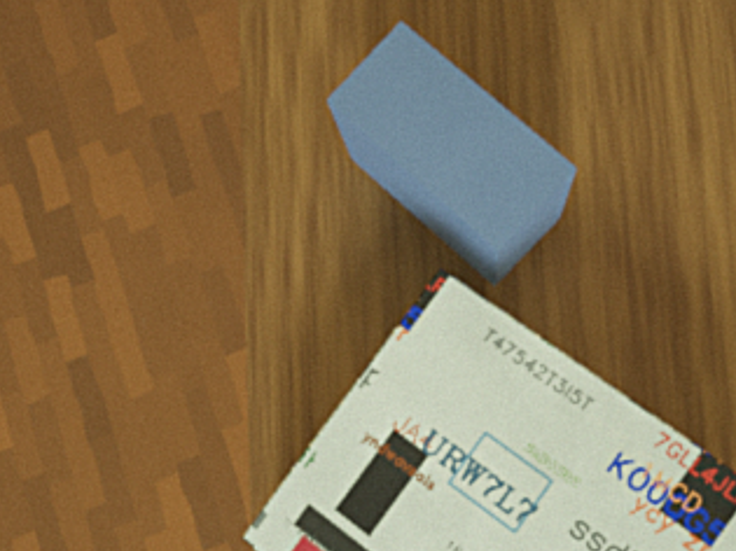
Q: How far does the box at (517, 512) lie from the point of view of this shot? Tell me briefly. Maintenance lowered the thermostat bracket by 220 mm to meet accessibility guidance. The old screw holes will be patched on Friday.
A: The box at (517, 512) sits 262 mm from the camera.
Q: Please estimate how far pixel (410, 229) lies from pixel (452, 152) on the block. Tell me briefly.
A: Pixel (452, 152) on the block and pixel (410, 229) are 62 mm apart.
